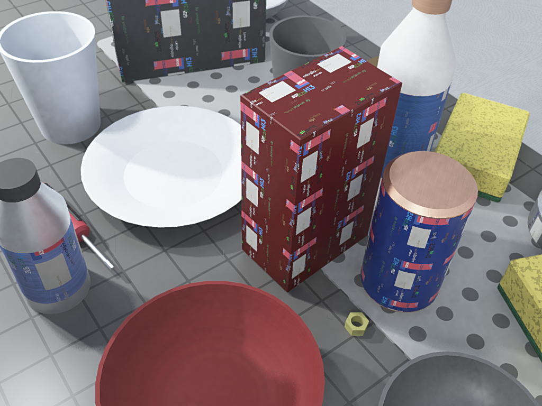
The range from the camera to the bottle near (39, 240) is 41 centimeters.
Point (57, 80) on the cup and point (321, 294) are 31 centimeters apart.
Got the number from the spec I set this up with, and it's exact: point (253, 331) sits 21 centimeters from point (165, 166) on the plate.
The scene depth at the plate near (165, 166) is 59 centimeters.
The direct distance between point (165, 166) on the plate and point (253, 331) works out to 21 centimeters.
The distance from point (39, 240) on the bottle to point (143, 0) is 32 centimeters.
